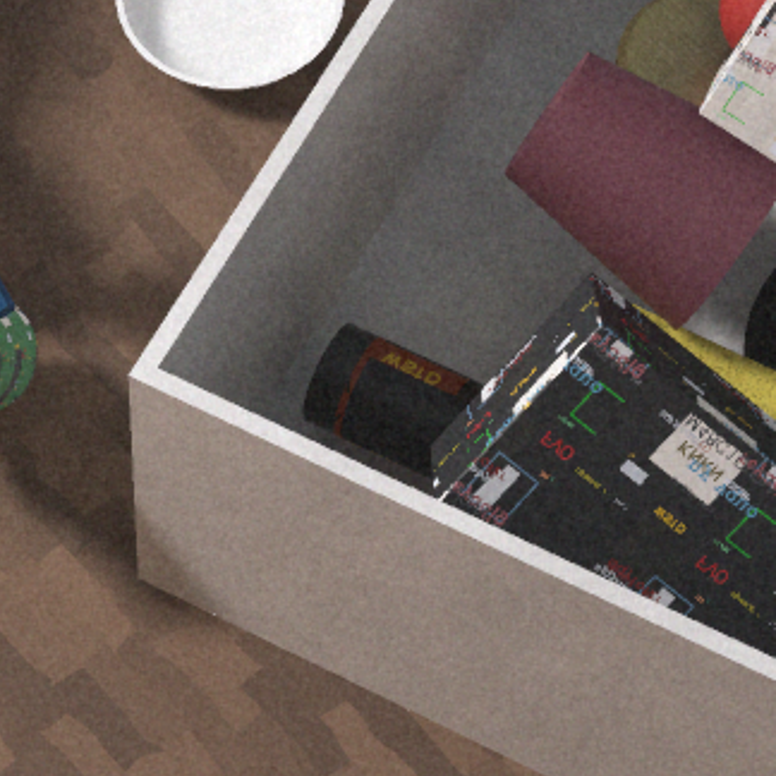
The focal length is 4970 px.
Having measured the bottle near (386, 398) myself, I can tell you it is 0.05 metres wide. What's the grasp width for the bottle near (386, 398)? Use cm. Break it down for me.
Physical size ≈ 5.0 cm, as given
So the width is 5.0 cm.
